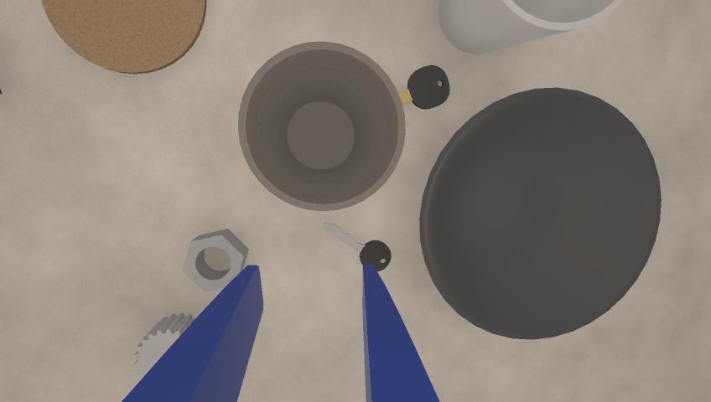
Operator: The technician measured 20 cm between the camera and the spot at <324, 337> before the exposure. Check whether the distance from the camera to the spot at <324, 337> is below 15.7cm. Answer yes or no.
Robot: No.
